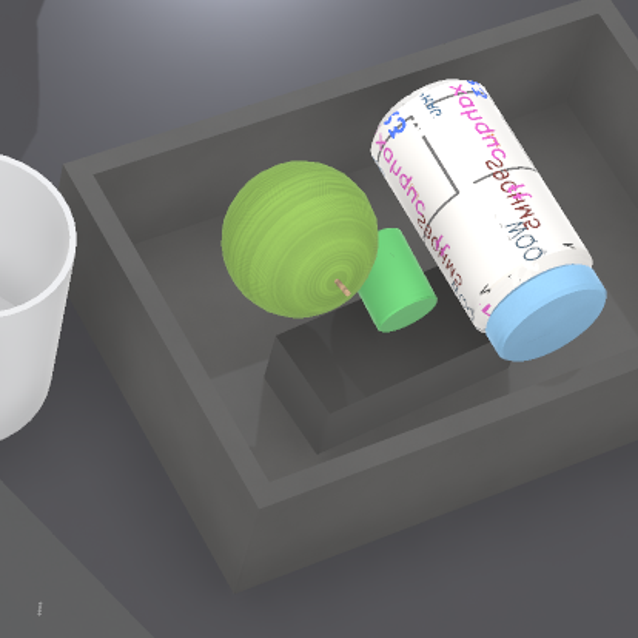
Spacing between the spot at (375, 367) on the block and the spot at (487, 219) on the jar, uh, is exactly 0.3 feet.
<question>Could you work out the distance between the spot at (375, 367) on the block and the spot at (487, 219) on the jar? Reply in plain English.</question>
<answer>Straight line: 0.3 feet.</answer>
